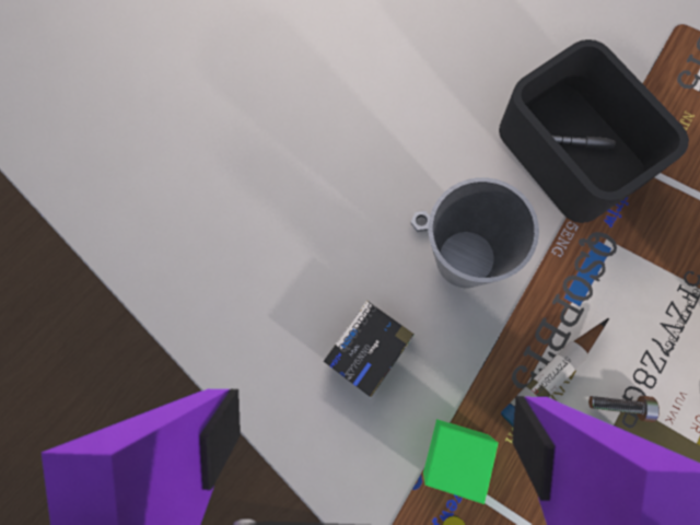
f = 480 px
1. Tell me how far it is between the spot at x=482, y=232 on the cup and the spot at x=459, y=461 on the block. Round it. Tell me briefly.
About 18 centimetres apart.
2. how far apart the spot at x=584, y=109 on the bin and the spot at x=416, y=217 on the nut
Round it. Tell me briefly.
Somewhere around 18 centimetres.
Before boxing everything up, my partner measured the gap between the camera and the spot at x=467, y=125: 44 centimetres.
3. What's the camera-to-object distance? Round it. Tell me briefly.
44 centimetres from the camera.
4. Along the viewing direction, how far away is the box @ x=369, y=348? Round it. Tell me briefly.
It's 38 centimetres away.
